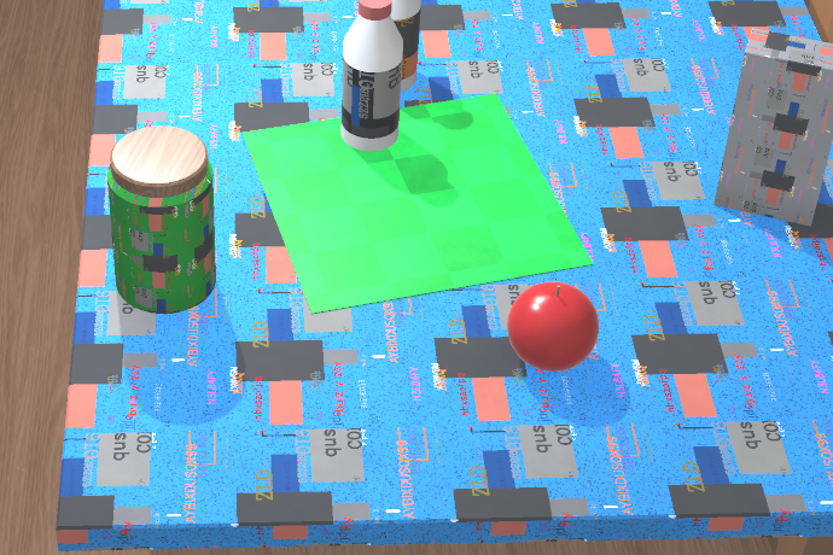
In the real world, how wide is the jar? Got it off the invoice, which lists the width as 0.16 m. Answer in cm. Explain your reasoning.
True size = 16.0 cm (from the question)
No estimate is needed, so the answer is 16.0 cm.
